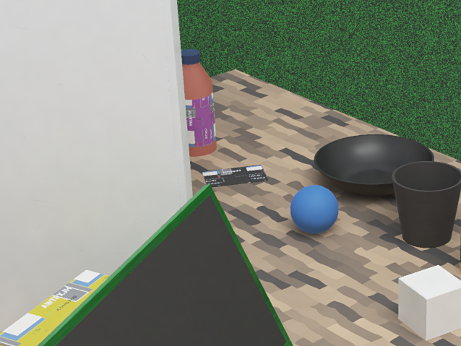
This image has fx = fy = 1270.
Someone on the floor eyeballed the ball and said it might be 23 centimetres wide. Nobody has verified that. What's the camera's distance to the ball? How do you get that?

Real span: about 6.0 cm
Endpoints: (293, 198), (335, 220)
Apparent span = sqrt((335 - 293)^2 + (220 - 198)^2) = 47 px
Distance = focal length * real span / apparent span = 1270 * 6.0 / 47 = 162.1 cm
